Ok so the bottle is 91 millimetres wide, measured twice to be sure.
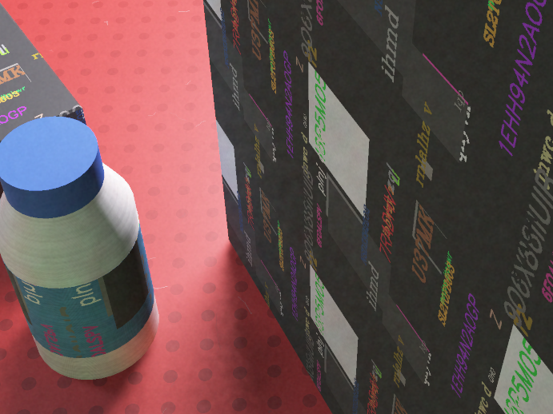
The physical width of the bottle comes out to 91 millimetres.
